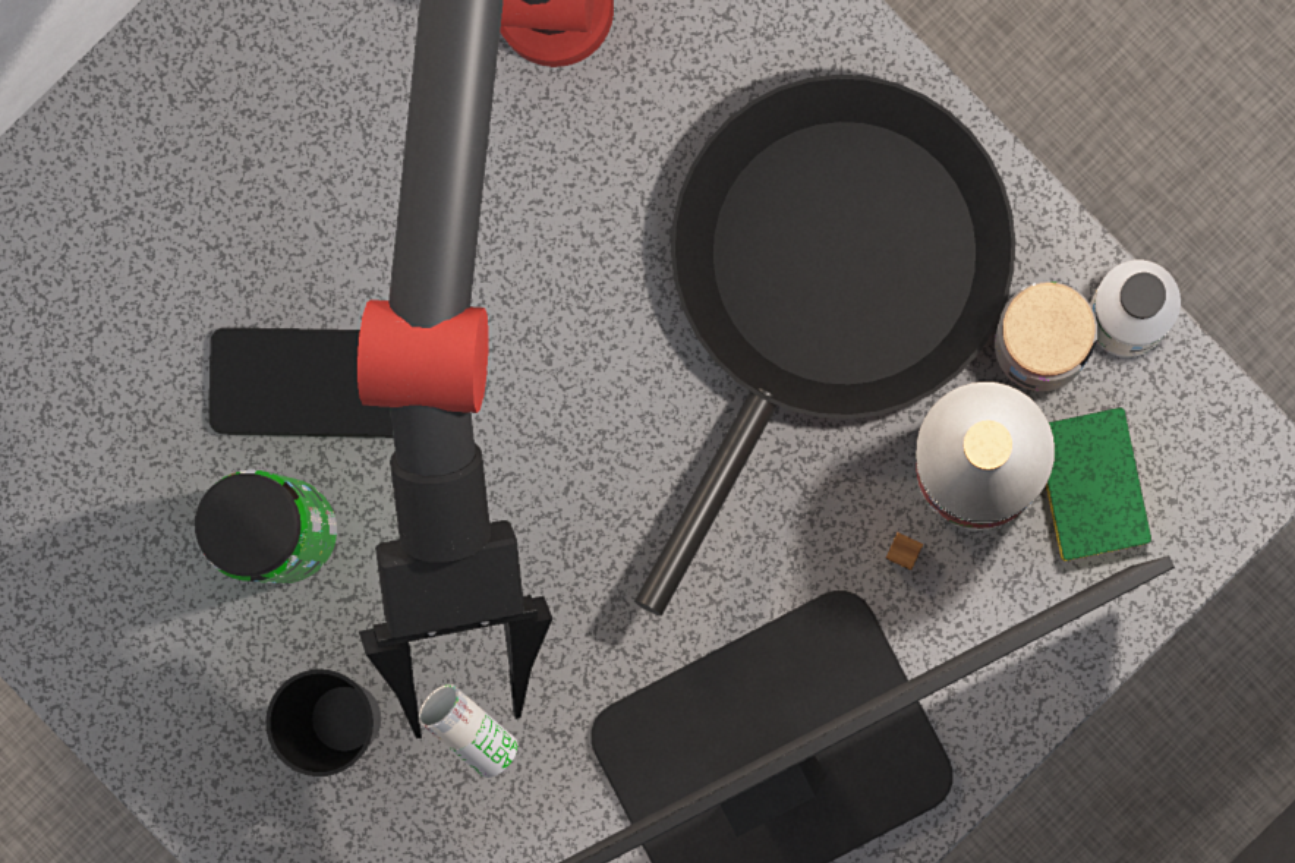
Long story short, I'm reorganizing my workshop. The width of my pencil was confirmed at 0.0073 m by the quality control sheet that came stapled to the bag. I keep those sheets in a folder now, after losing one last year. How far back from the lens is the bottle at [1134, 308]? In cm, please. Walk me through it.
Physical size ≈ 5.6 cm
Edge pixels: (1099, 286), (1168, 332)
Apparent size = √((1168 - 1099)² + (332 - 286)²) = 83 px
Focal length ≈ 3350 px
Distance = focal length × physical size / apparent size = 3350 × 5.6 / 83 = 226.0 cm
